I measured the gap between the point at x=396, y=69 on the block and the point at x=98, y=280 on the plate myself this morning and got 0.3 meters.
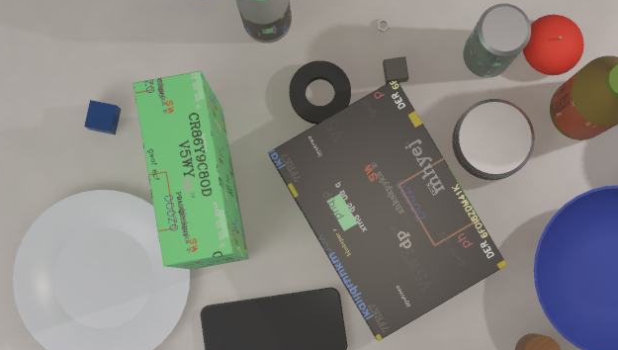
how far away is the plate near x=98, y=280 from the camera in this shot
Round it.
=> 1 meter.
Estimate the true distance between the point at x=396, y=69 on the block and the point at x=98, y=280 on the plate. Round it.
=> 0.3 meters.
